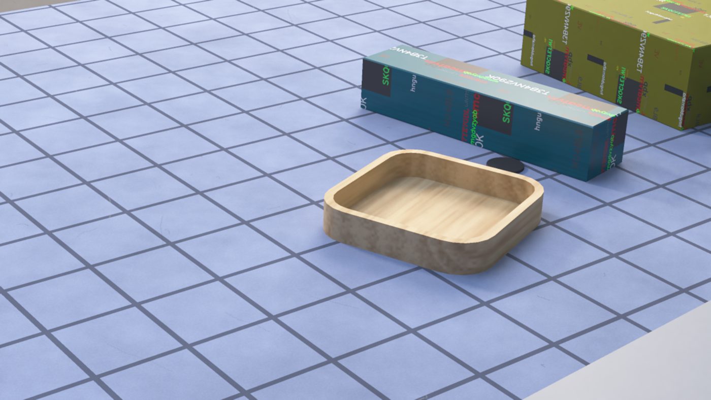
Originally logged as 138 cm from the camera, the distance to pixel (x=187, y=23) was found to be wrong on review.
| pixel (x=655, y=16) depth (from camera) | 96 cm |
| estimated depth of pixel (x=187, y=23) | 111 cm |
